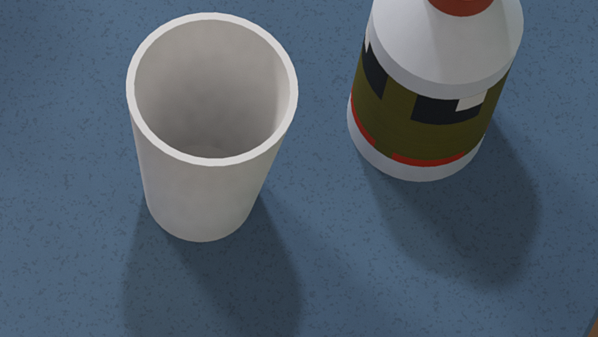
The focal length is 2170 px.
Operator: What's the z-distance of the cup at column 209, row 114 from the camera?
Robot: 894 mm
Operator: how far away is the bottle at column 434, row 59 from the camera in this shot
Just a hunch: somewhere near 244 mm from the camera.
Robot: 834 mm
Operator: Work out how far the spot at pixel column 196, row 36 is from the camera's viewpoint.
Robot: 844 mm
